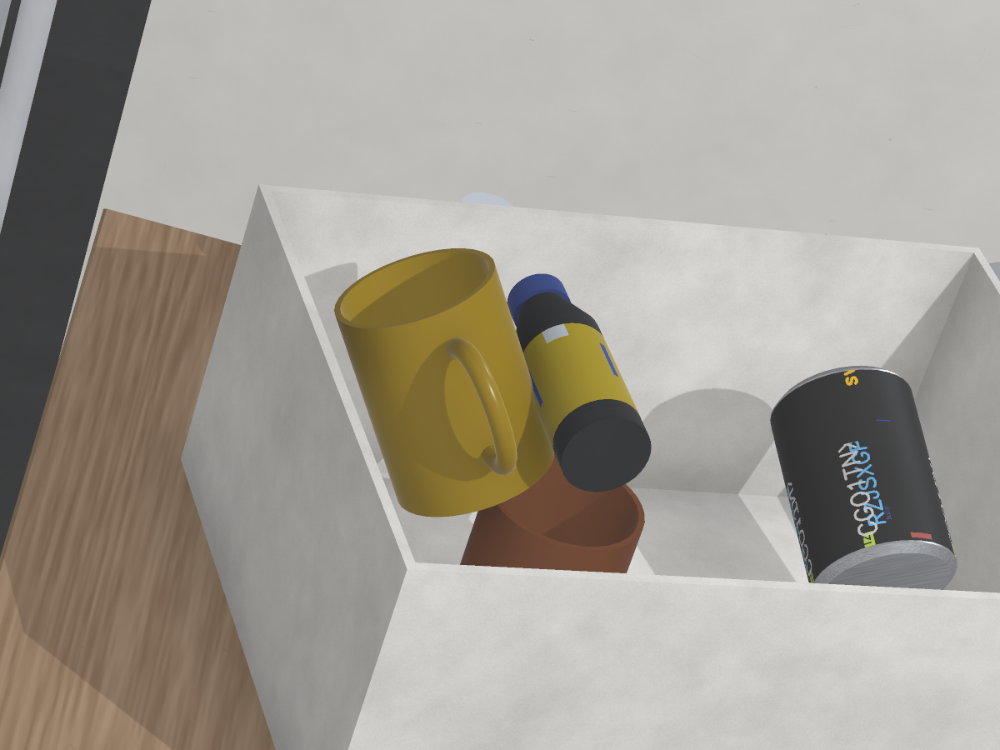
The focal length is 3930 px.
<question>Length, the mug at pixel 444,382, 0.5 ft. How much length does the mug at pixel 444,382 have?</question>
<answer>It's 0.5 ft long.</answer>
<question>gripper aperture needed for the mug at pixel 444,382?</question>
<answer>0.3 ft wide.</answer>
